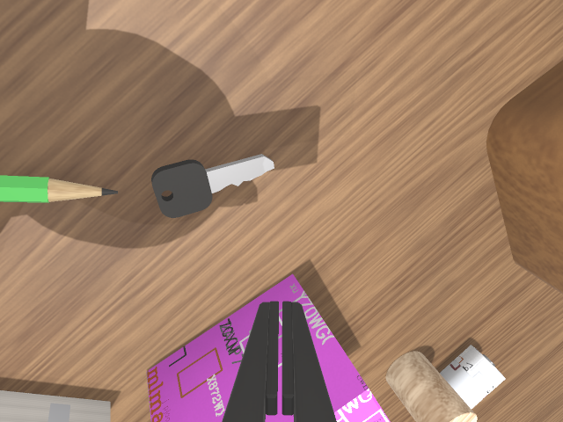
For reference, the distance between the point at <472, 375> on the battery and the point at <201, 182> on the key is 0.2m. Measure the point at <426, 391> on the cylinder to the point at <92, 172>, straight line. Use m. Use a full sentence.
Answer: Measured point to point, the point at <426, 391> on the cylinder and the point at <92, 172> are 0.19m apart.
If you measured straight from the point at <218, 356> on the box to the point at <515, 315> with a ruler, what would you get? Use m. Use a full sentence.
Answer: Measured in 3D, the distance from the point at <218, 356> on the box to the point at <515, 315> is 0.201m.
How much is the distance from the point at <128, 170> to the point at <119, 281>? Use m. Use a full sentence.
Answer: Going straight from the point at <128, 170> to the point at <119, 281> covers 0.042m.
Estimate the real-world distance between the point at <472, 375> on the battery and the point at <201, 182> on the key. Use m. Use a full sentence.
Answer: Going straight from the point at <472, 375> on the battery to the point at <201, 182> on the key covers 0.2m.
